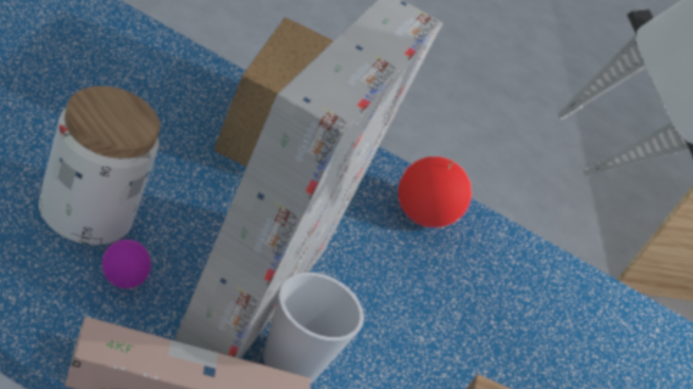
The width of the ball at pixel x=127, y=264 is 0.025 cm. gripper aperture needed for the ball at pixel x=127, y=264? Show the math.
0.025 cm can't be right, so I'll go by the picture.
Distance: about 95.8 cm
Endpoints: (102, 264), (150, 264)
Size in pixels = 150 - 102 = 48 px
Focal length: about 1120 px
Real size = distance * size in pixels / focal length = 95.8 * 48 / 1120 = 4.1 cm
